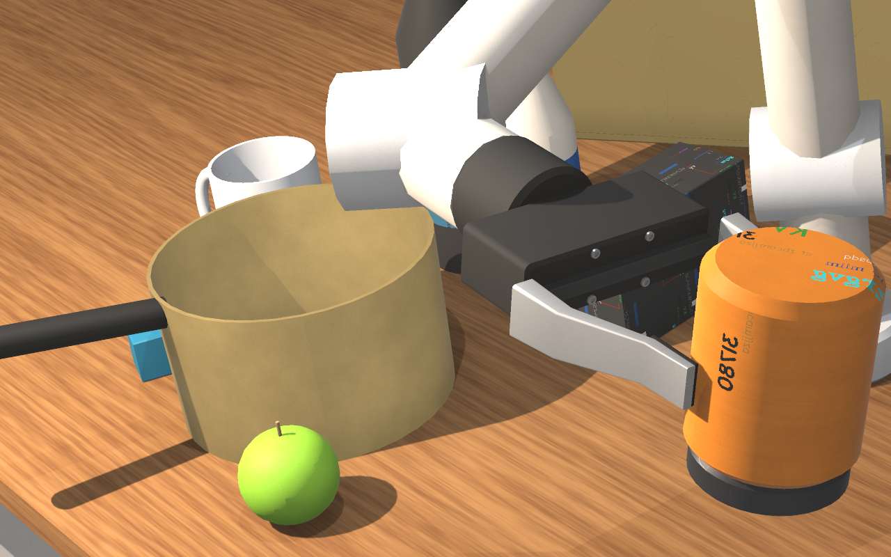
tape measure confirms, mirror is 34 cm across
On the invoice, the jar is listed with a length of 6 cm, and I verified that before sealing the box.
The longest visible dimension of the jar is 6 cm.
